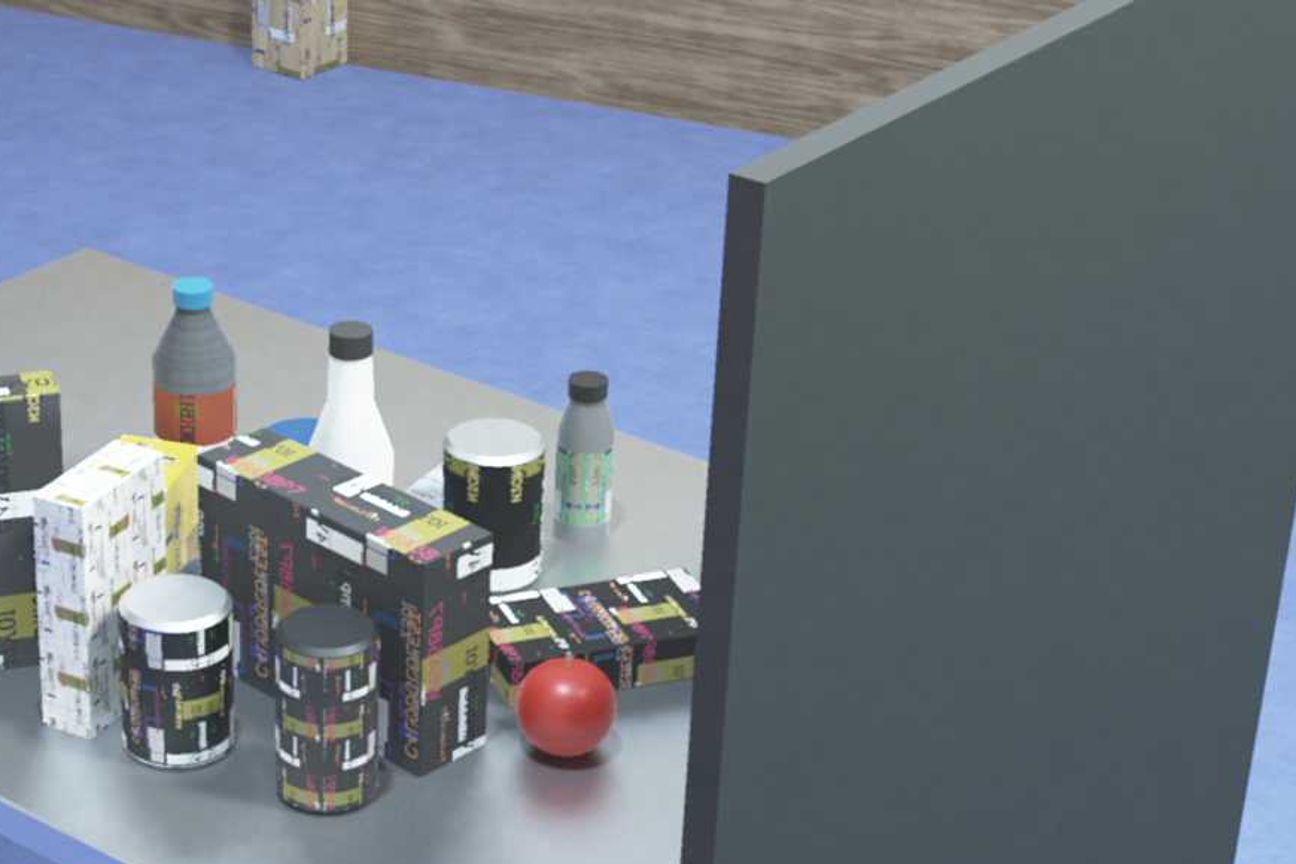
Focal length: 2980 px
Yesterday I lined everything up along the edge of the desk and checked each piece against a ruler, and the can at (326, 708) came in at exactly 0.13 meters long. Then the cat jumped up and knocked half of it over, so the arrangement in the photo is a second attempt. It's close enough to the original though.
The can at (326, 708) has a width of 0.06 meters.
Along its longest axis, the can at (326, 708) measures 0.13 meters.
